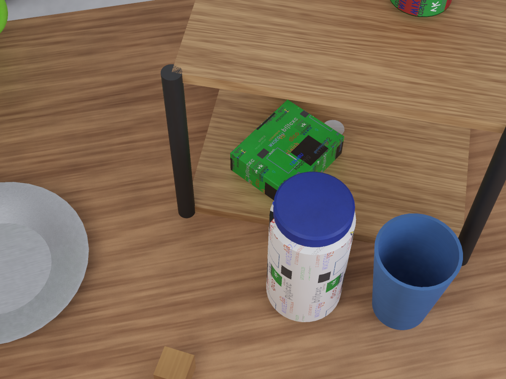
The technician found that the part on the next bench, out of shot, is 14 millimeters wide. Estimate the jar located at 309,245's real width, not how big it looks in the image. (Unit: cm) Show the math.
Distance ≈ 67.2 cm
Opposite edges: (268, 244), (350, 248)
Size in pixels = √((350 − 268)² + (248 − 244)²) = 82 px
Focal length ≈ 840 px
Actual size = distance × size in pixels ÷ focal length = 67.2 × 82 ÷ 840 = 6.6 cm
